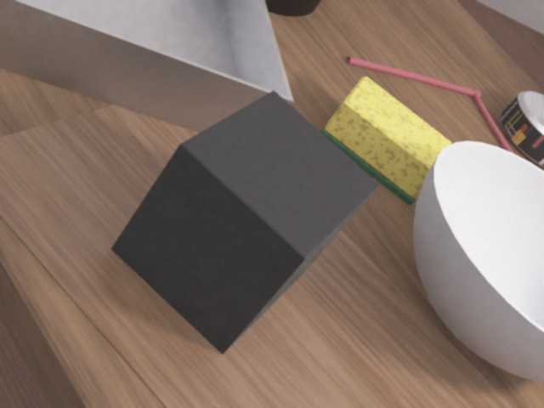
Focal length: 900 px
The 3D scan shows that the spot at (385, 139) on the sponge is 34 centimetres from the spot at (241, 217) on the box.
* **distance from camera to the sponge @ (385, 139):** 88.6 centimetres
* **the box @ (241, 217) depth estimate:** 58 centimetres
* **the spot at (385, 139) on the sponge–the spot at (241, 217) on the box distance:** 34 centimetres
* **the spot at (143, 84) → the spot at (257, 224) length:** 22.9 centimetres
